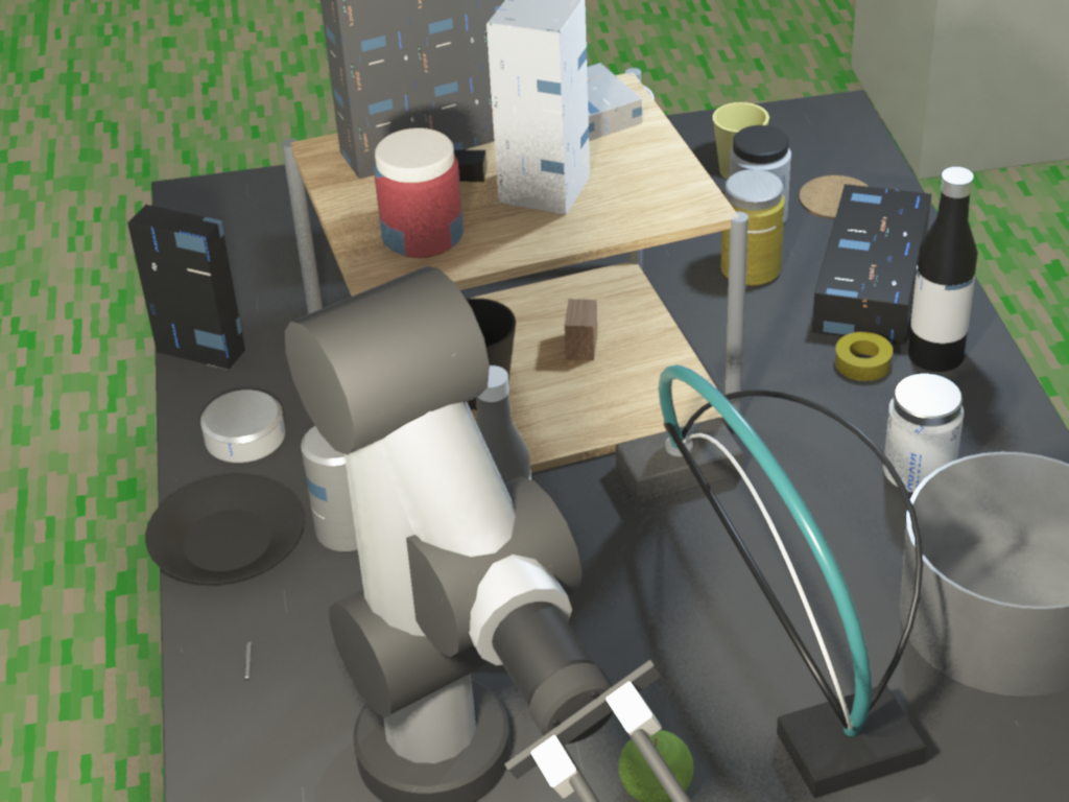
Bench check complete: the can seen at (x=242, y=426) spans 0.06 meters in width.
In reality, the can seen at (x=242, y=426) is 0.06 meters wide.
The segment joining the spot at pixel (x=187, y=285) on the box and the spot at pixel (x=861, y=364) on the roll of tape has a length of 0.54 meters.
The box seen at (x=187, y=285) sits 1.47 meters from the camera.
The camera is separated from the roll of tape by 1.46 meters.
